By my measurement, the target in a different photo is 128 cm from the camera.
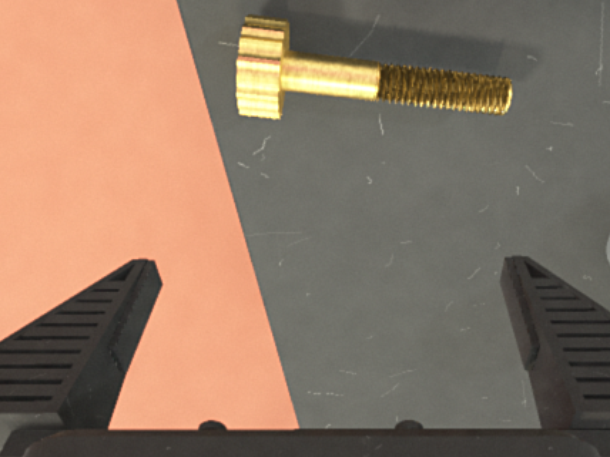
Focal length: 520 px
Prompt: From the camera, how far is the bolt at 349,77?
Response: 19 cm

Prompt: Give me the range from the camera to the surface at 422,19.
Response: 20 cm

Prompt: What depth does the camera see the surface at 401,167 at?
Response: 25 cm

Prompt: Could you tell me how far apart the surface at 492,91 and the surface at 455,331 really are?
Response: 19 cm

